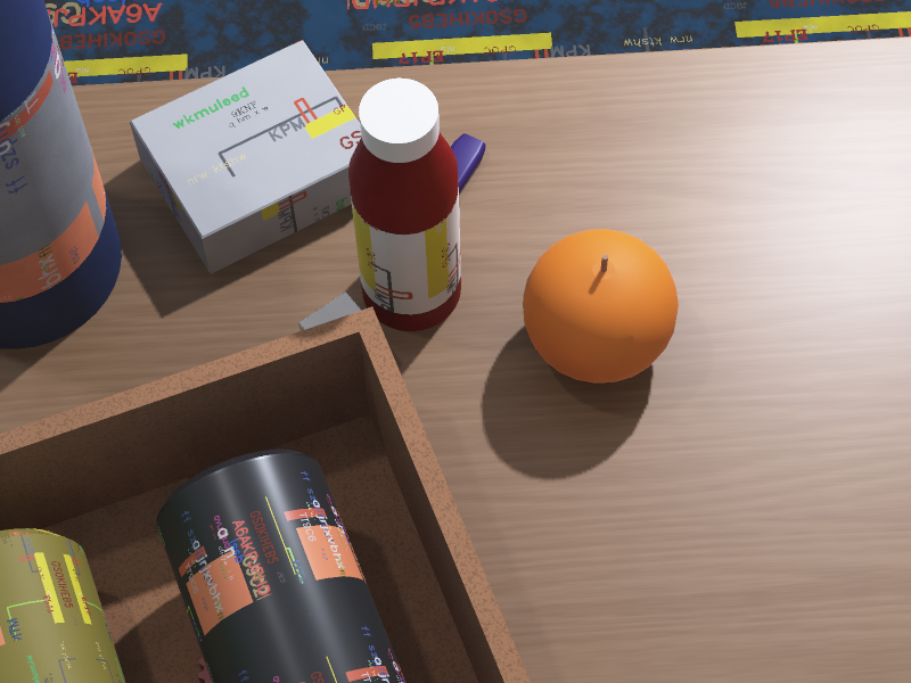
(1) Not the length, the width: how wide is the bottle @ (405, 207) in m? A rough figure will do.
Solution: 0.04
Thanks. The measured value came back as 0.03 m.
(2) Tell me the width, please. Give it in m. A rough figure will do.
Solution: 0.03
